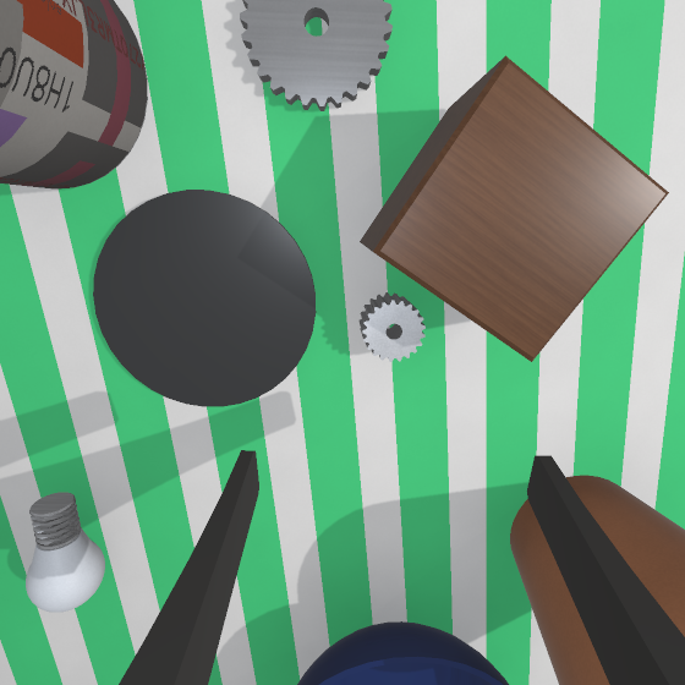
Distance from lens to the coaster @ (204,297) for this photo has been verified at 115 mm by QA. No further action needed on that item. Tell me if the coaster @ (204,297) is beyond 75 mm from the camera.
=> yes
